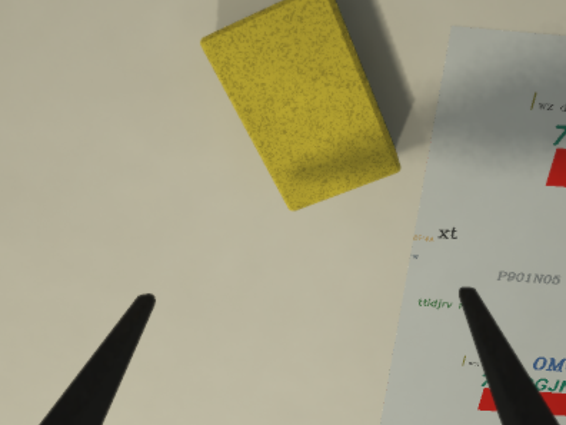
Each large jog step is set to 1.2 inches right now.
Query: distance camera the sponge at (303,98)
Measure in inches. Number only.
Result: 7.7
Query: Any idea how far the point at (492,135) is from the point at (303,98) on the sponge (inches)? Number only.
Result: 4.1
